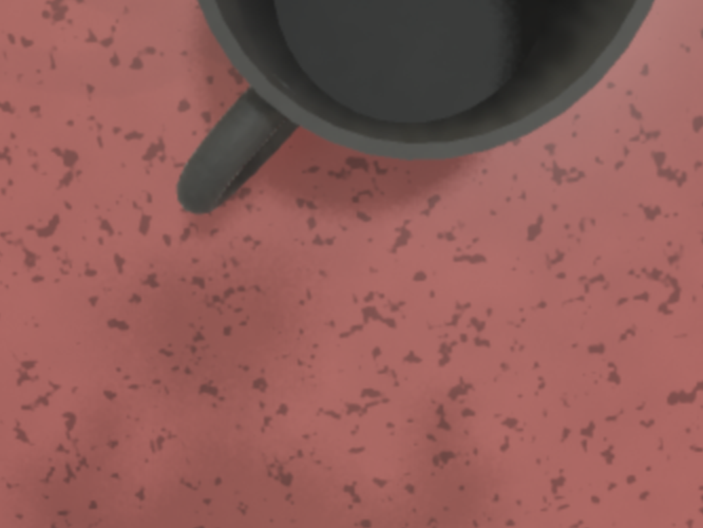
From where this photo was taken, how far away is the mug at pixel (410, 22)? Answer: Along the camera's viewing axis, the mug at pixel (410, 22) is 0.229 m out.
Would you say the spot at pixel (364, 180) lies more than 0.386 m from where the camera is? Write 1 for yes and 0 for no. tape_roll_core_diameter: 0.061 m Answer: 0
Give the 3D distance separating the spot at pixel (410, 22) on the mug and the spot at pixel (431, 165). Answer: Measured point to point, the spot at pixel (410, 22) on the mug and the spot at pixel (431, 165) are 0.042 m apart.
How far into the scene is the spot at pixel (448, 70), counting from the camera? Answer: Seen from the camera, the spot at pixel (448, 70) lies at a depth of 0.231 m.
